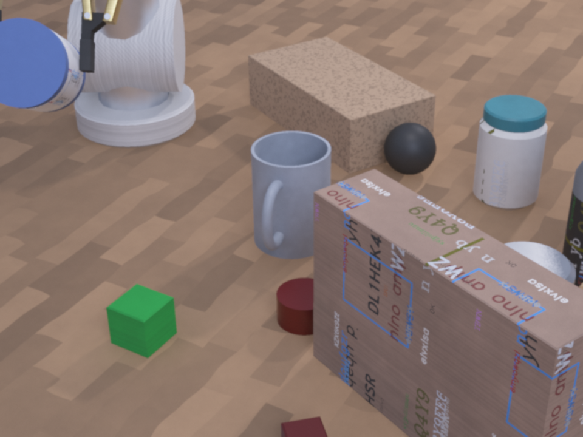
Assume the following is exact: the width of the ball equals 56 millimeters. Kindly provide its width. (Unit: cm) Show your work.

Physical span = 5.6 cm (your figure)
Answer: 5.6 cm
